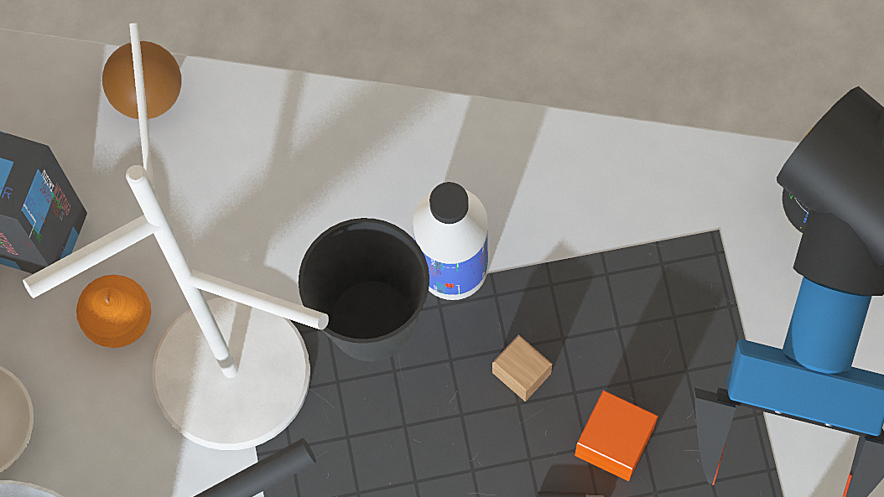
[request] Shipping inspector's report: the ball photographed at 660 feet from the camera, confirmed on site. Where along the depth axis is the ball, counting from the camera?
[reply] It looks closer to 5.8 feet, so I'd double-check that 660 feet.
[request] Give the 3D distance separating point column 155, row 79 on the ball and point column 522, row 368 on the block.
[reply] My estimate is 1.3 feet.
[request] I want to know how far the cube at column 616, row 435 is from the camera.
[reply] The depth is 5.6 feet.
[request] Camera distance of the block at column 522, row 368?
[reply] It's roughly 5.7 feet from the lens.
